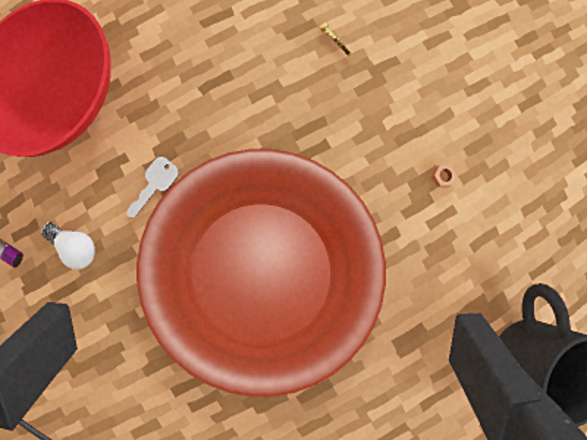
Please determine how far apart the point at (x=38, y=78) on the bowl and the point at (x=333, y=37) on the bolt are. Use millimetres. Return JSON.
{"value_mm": 246}
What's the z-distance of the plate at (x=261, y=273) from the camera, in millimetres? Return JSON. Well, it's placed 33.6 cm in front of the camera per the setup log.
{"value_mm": 336}
